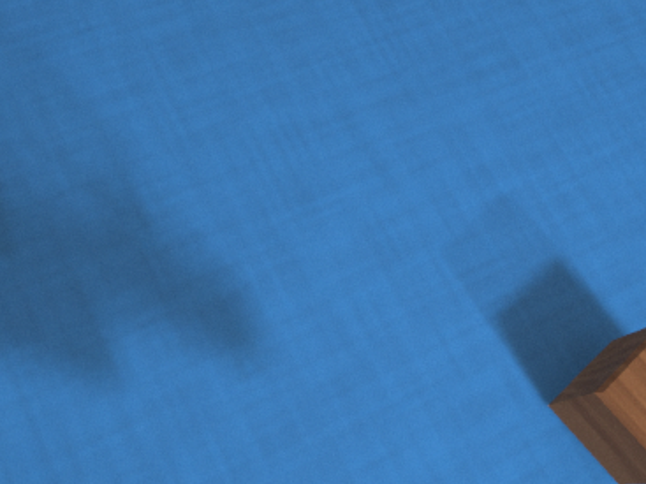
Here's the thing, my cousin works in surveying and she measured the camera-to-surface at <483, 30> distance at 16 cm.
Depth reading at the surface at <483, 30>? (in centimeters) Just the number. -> 16
